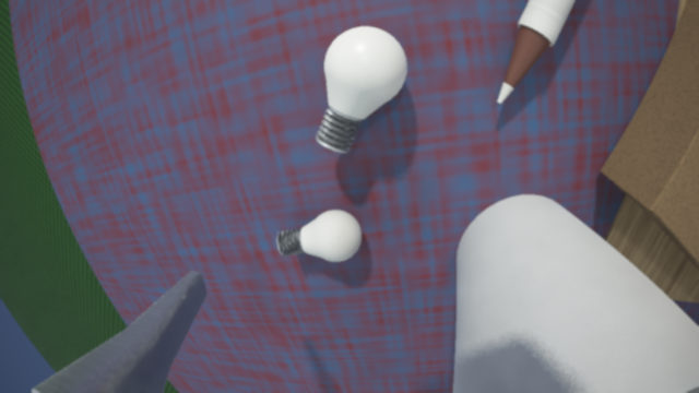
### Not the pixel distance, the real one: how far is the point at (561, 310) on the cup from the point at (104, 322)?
approx. 221.4 centimeters

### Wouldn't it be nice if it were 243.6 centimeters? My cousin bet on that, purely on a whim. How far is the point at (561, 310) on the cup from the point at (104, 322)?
approx. 221.4 centimeters

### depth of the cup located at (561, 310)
approx. 6.4 centimeters

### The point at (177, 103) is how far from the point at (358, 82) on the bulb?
approx. 9.3 centimeters

